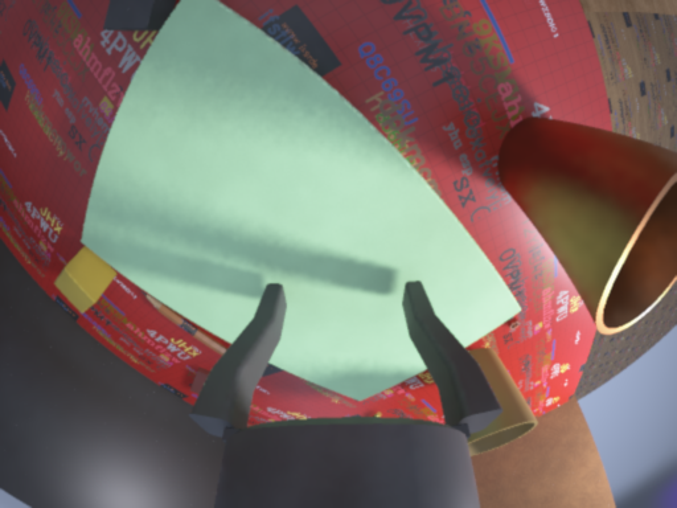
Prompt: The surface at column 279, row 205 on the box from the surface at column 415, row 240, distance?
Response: 66 millimetres.

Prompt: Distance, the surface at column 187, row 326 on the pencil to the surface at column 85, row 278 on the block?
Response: 93 millimetres.

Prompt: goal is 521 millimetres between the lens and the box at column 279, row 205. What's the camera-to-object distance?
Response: 121 millimetres.

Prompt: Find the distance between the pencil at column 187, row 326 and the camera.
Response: 203 millimetres.

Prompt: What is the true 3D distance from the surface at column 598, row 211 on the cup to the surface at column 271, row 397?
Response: 327 millimetres.

